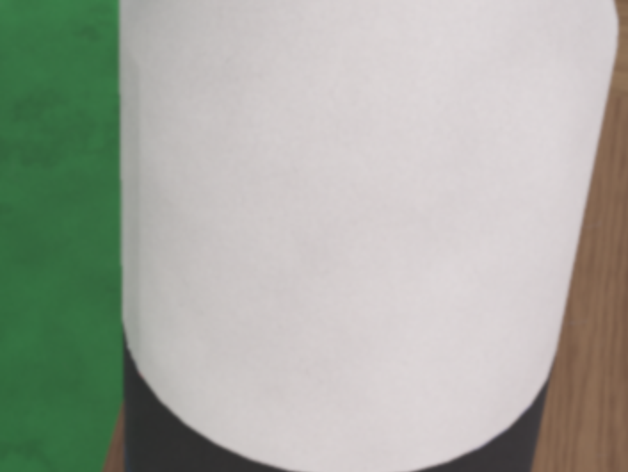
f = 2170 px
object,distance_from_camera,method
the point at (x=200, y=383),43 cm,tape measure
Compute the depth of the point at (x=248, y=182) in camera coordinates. Depth: 38.5 cm.
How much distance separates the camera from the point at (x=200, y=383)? The camera is 43 cm from the point at (x=200, y=383).
